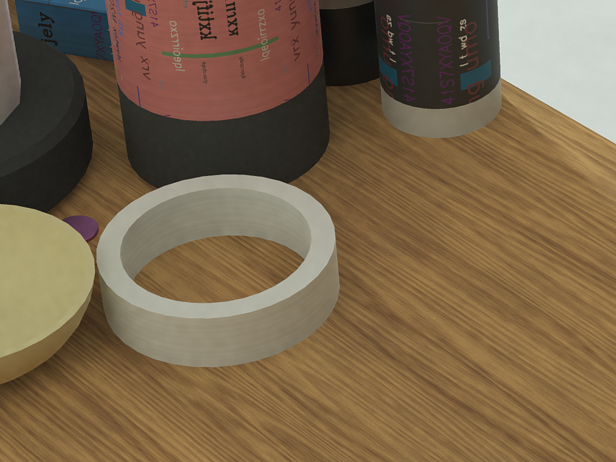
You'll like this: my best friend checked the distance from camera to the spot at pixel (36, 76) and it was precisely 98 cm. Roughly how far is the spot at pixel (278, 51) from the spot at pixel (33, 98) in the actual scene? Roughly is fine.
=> approx. 9 cm
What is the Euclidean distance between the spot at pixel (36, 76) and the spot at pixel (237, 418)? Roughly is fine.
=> approx. 18 cm
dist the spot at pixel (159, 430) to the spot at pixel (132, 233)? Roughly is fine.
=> approx. 9 cm
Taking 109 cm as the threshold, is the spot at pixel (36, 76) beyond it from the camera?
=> no
